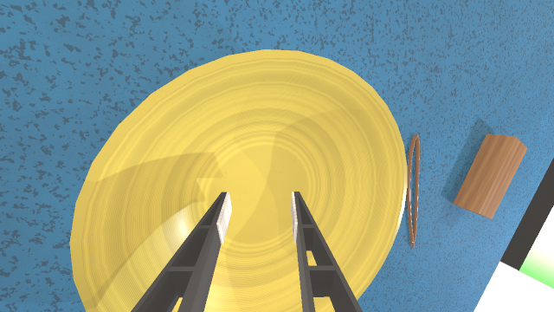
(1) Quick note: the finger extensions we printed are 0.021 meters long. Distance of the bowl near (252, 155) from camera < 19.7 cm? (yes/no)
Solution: Yes
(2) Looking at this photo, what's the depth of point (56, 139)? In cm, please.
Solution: 9.7
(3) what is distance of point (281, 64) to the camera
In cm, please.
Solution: 8.5
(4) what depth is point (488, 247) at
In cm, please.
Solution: 31.9
